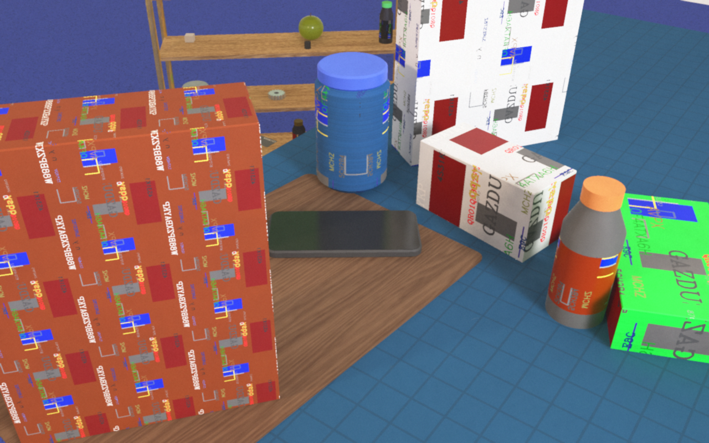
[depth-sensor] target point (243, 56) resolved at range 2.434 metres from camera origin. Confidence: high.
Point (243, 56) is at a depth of 2.434 metres.
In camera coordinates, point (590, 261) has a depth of 0.613 metres.
